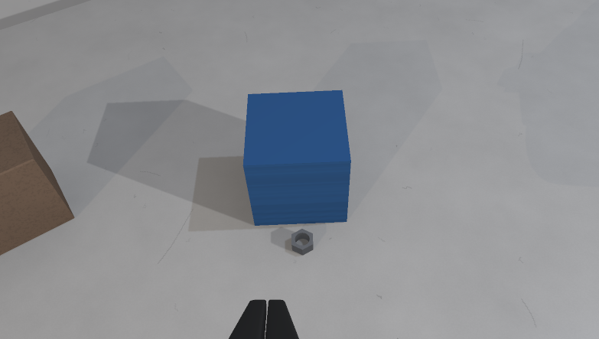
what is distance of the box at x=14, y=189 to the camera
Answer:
0.273 meters
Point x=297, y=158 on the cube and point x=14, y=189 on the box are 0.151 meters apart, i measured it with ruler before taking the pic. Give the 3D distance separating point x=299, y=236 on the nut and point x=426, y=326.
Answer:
0.083 meters
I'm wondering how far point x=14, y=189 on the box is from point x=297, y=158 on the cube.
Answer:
0.151 meters
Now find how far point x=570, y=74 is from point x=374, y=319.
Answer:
0.251 meters
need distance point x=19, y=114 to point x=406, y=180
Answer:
0.283 meters
